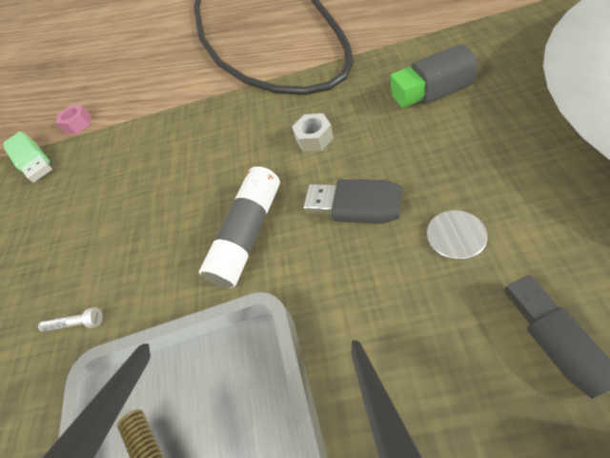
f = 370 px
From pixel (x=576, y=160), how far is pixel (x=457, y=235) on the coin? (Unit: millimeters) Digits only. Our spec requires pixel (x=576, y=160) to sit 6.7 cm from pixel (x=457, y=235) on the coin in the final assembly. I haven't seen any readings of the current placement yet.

57

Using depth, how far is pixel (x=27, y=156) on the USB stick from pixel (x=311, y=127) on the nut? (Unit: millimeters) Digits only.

159

